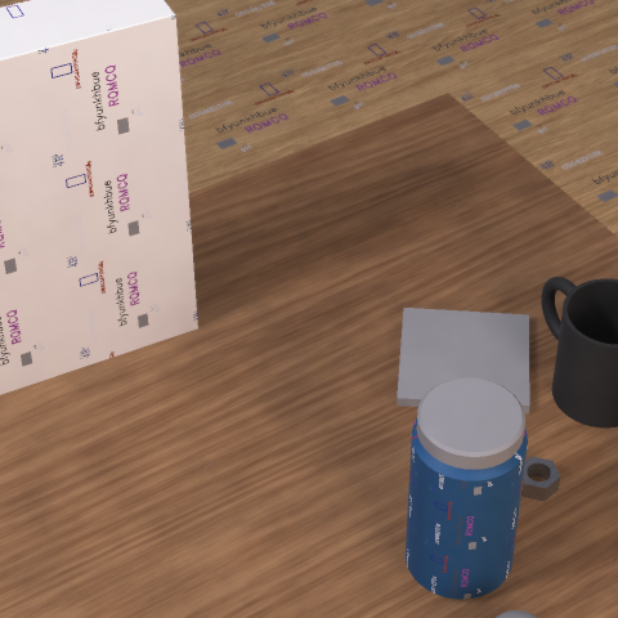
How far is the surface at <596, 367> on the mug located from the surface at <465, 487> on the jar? My estimate is 193 mm.
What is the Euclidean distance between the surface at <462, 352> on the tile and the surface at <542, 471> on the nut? Roughly 123 mm.
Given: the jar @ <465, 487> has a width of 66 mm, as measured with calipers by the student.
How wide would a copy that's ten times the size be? It works out to 660 mm.
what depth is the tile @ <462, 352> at Depth: 1178 mm.
